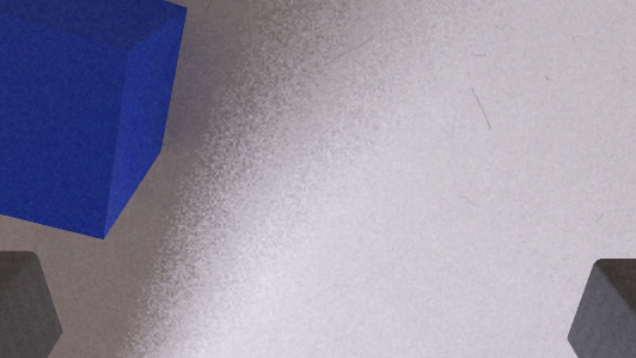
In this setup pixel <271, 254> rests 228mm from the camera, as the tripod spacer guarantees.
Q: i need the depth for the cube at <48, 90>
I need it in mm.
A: 124mm
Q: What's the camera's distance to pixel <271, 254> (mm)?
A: 228mm
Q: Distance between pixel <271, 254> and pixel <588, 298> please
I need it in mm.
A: 153mm
